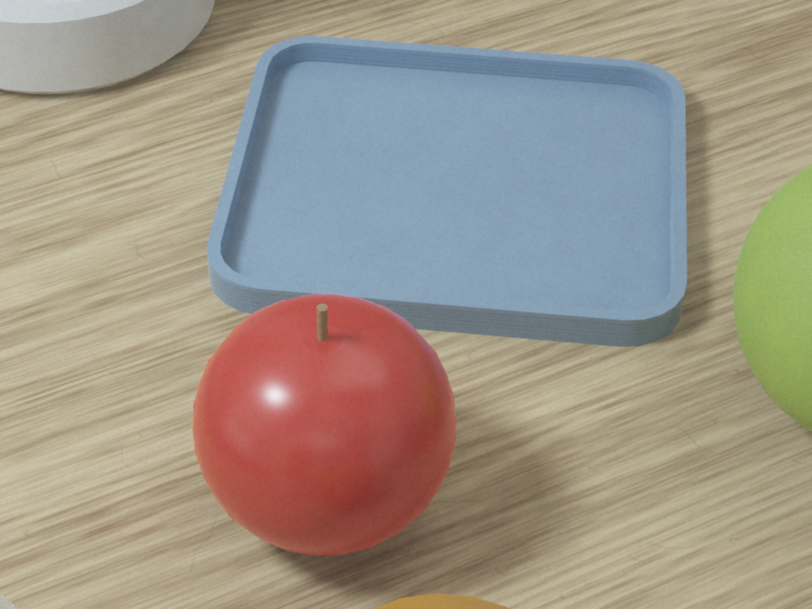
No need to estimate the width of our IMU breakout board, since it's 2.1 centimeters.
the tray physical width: 13.8 centimeters
